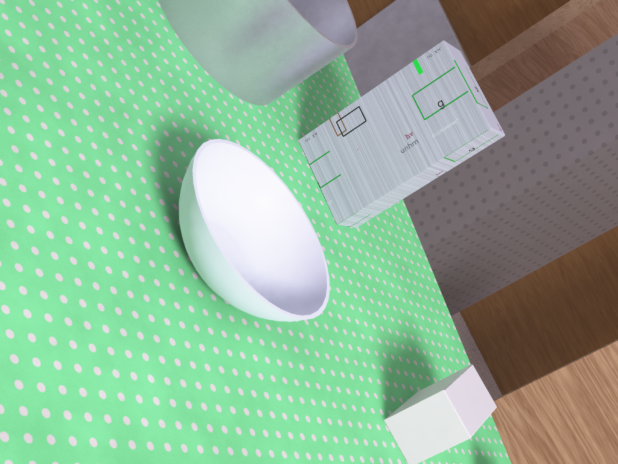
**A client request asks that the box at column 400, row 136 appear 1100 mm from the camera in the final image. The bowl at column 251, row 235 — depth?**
699 mm

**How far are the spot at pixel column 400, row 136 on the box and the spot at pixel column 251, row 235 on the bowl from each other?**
200 mm

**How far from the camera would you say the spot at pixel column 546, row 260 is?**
2579 mm

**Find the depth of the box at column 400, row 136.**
832 mm

